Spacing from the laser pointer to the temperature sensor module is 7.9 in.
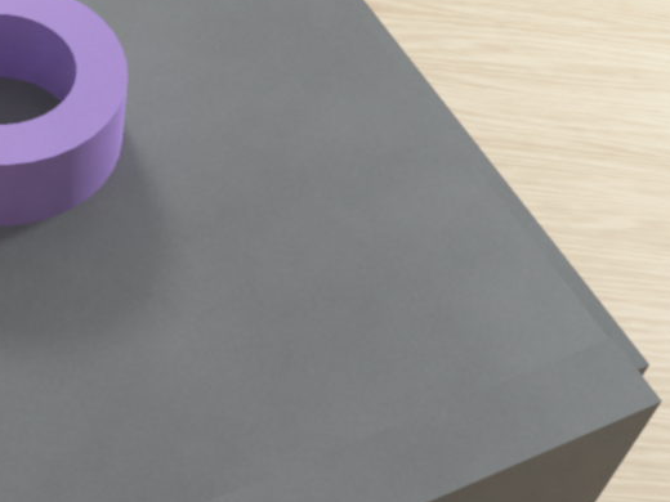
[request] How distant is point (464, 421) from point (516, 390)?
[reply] 0.5 in
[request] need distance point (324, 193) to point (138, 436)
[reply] 2.9 in
